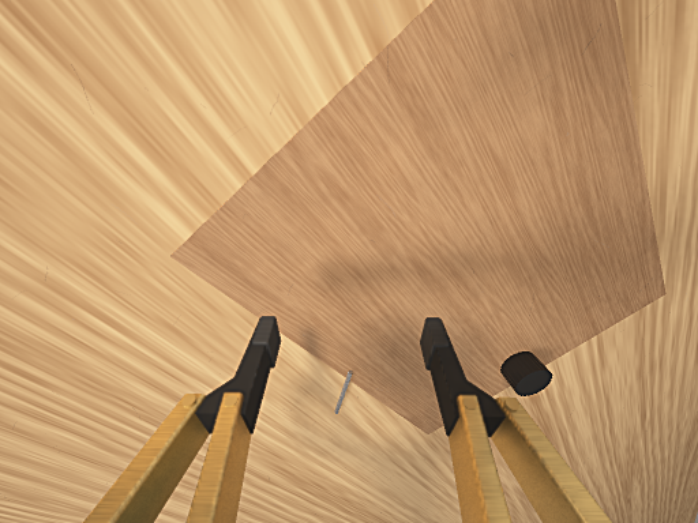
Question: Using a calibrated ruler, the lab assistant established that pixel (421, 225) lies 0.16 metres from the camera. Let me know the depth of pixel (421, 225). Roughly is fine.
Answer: 0.16 metres

